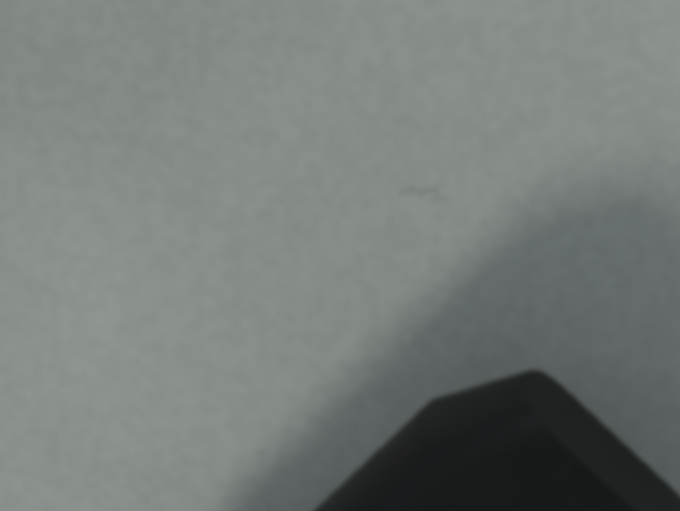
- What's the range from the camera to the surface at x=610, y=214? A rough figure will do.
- About 11 cm.
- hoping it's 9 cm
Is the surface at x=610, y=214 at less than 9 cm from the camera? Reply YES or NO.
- NO
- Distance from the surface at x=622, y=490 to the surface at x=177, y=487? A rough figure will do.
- Around 3 cm.
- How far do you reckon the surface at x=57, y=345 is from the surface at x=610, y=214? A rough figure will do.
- roughly 4 cm
